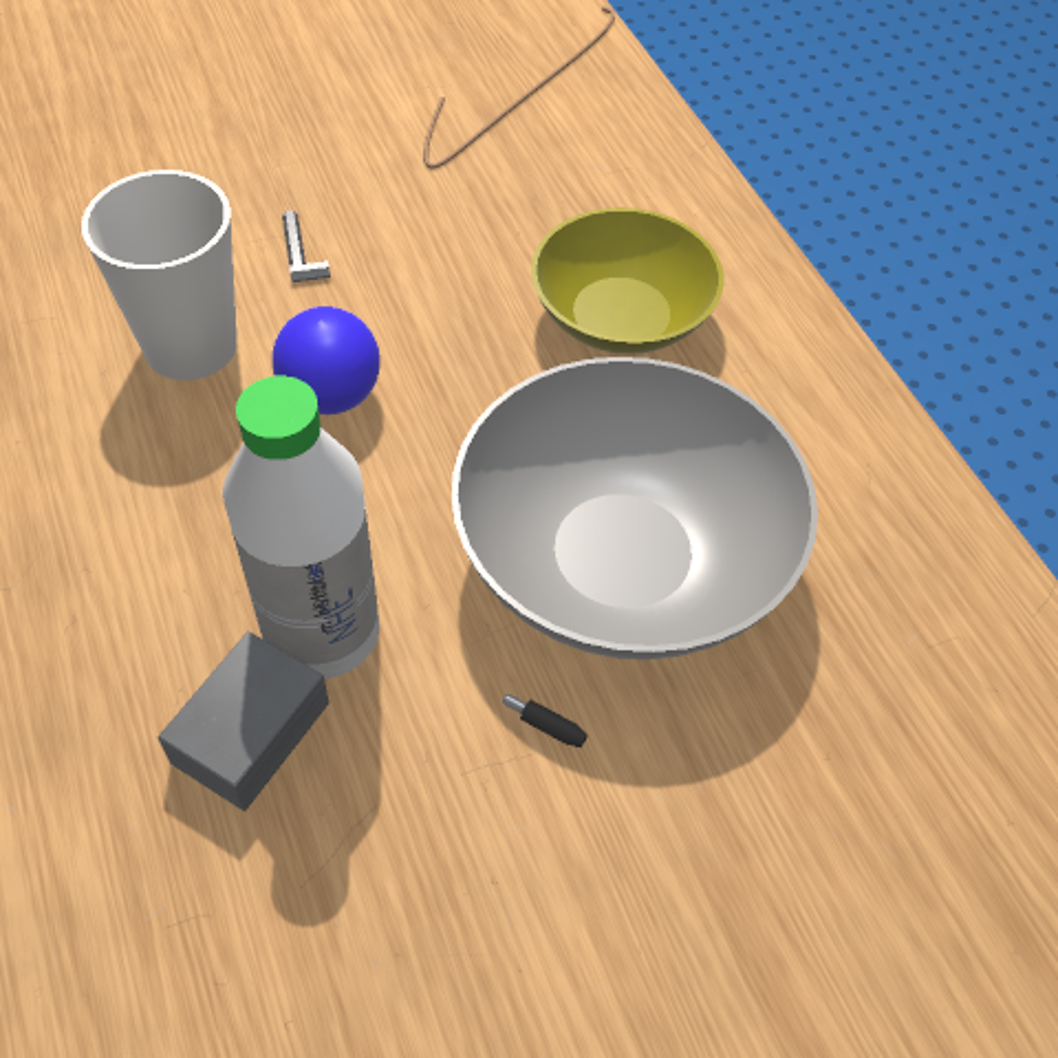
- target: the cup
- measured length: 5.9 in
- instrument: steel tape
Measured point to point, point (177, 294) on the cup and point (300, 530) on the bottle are 10.8 in apart.
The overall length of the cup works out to 5.9 in.
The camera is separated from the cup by 33 in.
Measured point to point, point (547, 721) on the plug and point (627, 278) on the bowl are 15.9 in apart.
